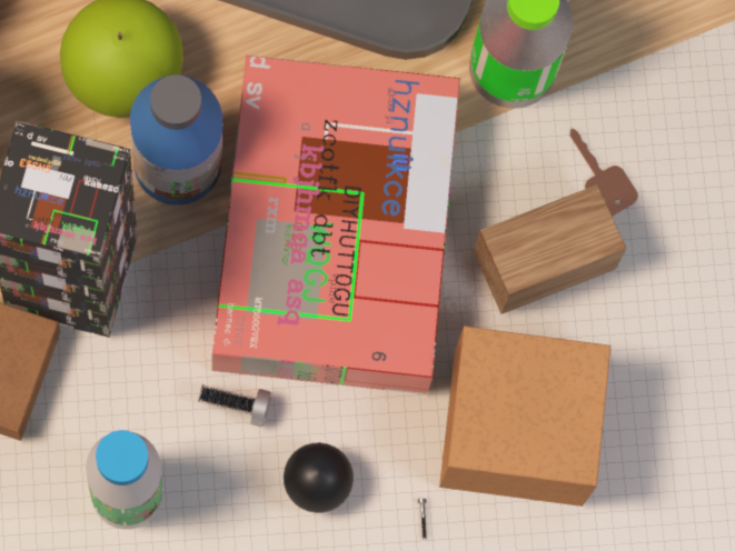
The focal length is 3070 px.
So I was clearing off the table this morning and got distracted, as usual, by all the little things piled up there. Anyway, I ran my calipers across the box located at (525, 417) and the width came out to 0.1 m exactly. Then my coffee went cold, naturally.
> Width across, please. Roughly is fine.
0.1 m
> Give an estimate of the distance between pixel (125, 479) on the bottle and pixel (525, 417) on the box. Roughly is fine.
Approximately 0.3 m
